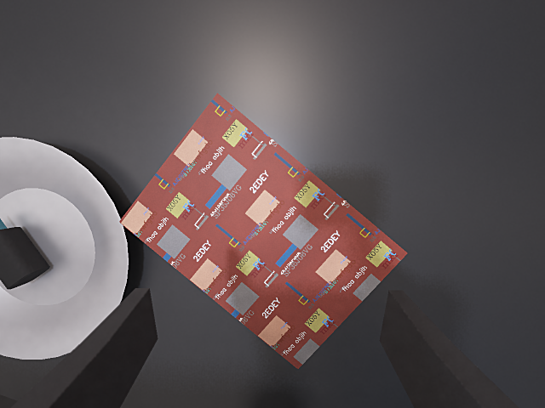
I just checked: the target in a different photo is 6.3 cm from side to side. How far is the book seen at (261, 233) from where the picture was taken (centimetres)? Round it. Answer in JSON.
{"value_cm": 17}
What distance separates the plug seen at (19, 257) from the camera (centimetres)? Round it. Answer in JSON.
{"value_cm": 19}
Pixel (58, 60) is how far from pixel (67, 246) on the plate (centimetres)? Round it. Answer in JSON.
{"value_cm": 16}
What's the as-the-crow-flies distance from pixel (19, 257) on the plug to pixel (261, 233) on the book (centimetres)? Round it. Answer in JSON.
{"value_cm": 20}
